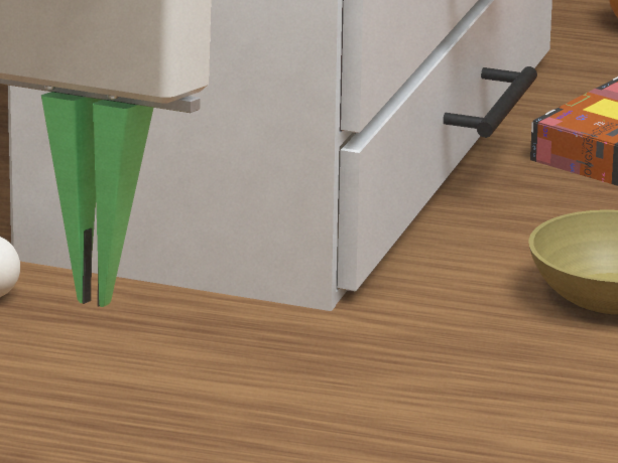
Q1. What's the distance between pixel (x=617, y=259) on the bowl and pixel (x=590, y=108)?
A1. 0.7 feet.

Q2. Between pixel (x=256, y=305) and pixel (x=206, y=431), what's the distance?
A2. 0.6 feet.

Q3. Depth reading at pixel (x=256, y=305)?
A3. 6.5 feet.

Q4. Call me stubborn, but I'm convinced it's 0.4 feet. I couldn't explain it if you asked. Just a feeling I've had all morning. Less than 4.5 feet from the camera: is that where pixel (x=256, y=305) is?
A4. No.

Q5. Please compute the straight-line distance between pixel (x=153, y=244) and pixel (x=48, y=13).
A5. 1.7 feet.

